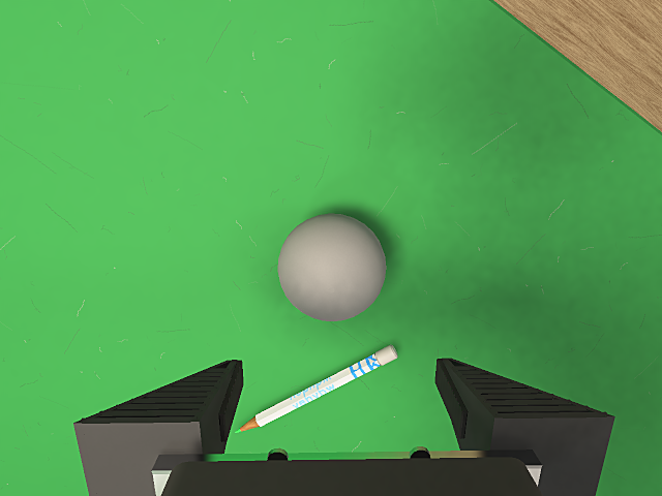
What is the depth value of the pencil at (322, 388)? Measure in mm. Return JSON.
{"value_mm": 269}
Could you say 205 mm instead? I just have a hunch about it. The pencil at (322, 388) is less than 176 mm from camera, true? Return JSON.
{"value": false}
